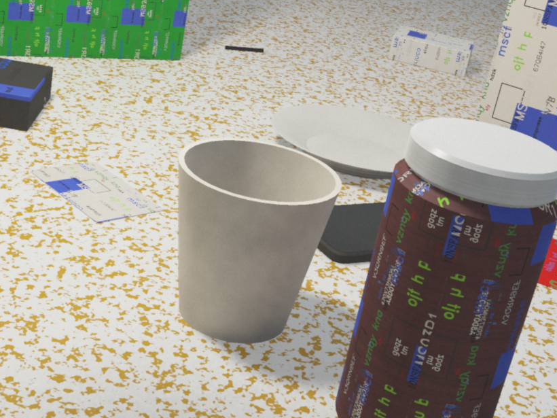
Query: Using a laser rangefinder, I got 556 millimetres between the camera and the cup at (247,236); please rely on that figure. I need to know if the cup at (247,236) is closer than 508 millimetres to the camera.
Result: No
